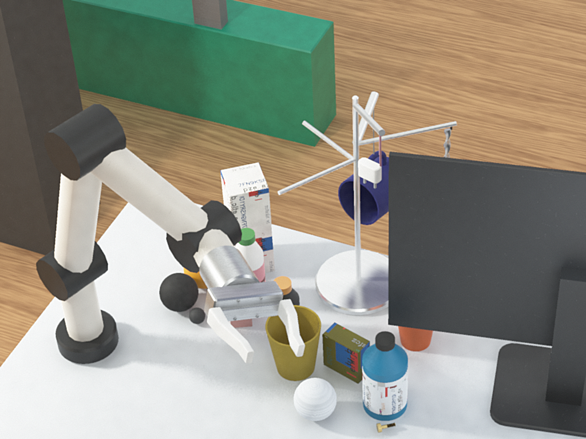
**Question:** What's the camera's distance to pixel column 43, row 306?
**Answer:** 3.69 meters

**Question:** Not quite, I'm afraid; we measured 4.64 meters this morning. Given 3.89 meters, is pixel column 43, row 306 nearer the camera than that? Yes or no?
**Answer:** no

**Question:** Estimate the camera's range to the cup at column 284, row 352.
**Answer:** 2.71 meters

